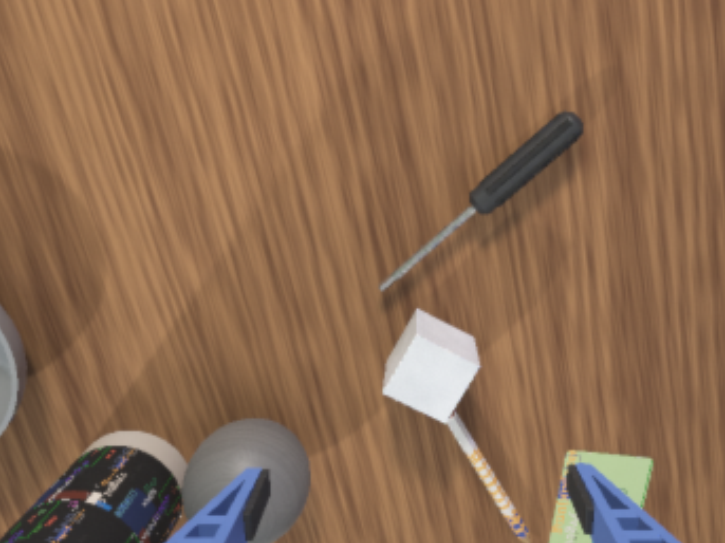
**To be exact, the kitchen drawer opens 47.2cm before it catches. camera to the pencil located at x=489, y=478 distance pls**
33.3cm

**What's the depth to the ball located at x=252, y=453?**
29.4cm

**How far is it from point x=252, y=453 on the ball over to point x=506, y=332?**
15cm

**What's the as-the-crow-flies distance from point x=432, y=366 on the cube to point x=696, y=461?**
18.6cm

